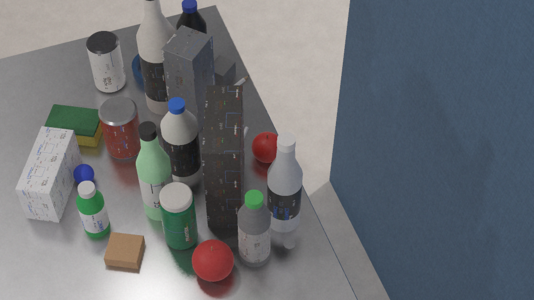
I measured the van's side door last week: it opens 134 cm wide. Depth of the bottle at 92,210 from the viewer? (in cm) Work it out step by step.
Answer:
Real size ≈ 4.6 cm
Edge pixels: (79, 212), (105, 205)
Size in pixels = √((105 − 79)² + (212 − 205)²) = 27 px
Focal length ≈ 810 px
Depth = focal length × real size / size in pixels = 810 × 4.6 / 27 = 138.0 cm
